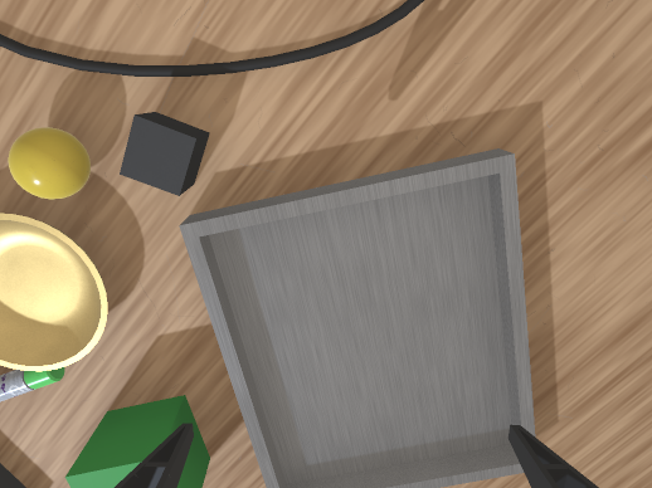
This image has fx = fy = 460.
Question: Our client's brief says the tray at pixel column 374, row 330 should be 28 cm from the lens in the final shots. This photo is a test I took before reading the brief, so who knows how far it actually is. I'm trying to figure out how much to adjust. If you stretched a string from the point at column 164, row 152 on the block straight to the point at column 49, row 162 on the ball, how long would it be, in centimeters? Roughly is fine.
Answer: Roughly 4 cm

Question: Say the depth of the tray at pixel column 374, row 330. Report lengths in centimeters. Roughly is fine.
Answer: Roughly 23 cm

